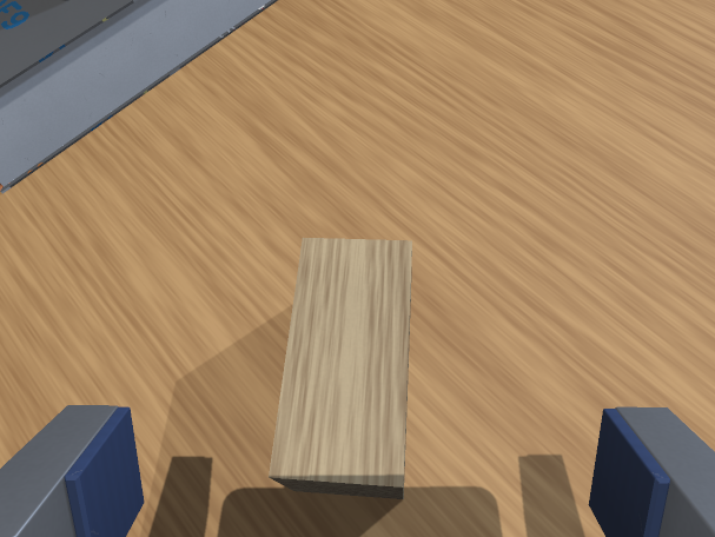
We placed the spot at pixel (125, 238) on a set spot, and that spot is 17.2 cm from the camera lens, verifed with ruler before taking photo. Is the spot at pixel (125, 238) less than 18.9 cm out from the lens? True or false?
True
